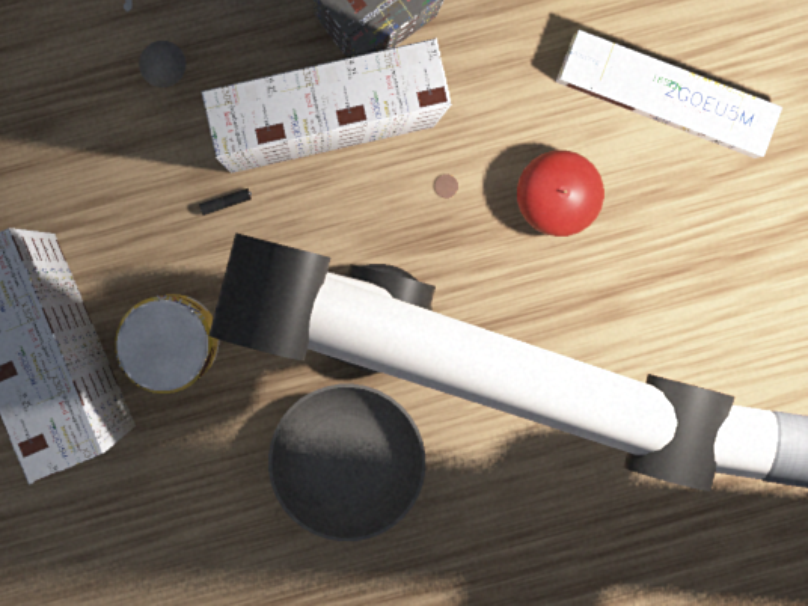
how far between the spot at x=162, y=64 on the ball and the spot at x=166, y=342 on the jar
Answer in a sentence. They're about 0.25 m apart.
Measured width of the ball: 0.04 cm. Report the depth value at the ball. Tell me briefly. Maybe 2.01 m.
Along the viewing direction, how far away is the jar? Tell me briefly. Around 1.89 m.
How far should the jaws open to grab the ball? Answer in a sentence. That 0.04 cm doesn't fit this picture. I'd estimate 0.04 m.
